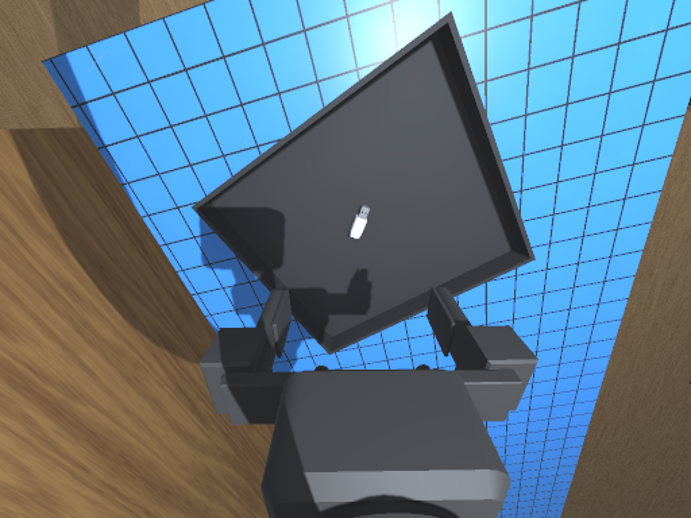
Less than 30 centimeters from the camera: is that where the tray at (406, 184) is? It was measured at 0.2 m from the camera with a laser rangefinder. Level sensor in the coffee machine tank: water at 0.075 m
yes
